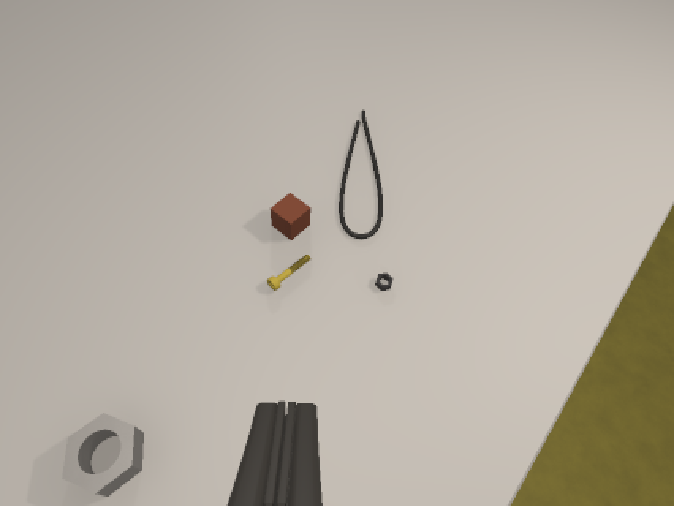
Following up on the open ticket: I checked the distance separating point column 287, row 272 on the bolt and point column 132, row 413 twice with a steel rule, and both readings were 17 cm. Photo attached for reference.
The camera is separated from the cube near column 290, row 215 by 42 cm.
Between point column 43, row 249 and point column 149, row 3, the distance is 46.8 cm.
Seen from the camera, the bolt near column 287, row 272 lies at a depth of 40.6 cm.
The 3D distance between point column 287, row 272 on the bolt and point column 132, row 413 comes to 17 cm.
